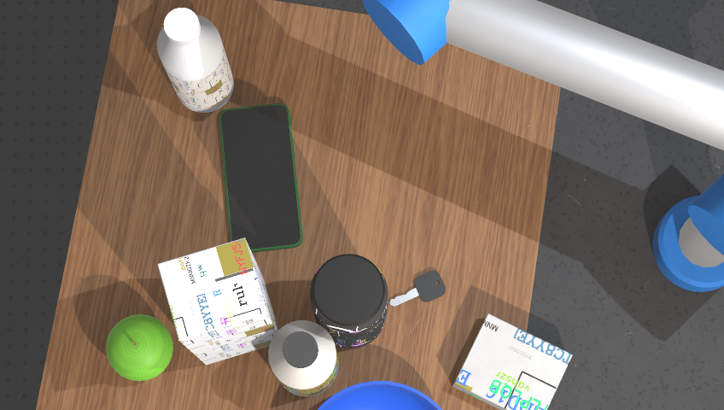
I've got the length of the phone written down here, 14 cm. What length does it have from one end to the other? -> 14 cm
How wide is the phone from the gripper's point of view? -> 6.7 cm
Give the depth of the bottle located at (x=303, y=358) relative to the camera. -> 124.6 cm
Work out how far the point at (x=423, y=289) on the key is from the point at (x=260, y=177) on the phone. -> 18.6 cm
